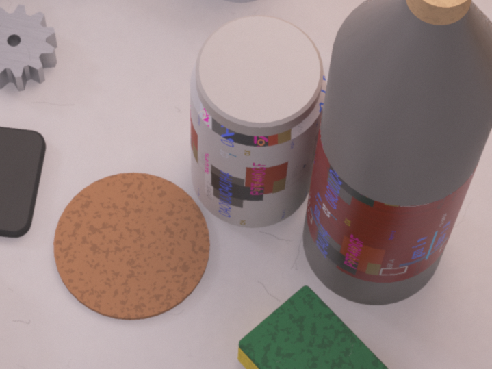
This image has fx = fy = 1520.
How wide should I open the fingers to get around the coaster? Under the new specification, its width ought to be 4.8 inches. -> Looks like 3.9 inches.
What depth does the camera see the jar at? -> Roughly 33.1 inches.
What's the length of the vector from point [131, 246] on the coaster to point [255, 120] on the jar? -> They're about 6.3 inches apart.
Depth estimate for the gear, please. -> 39.6 inches or so.
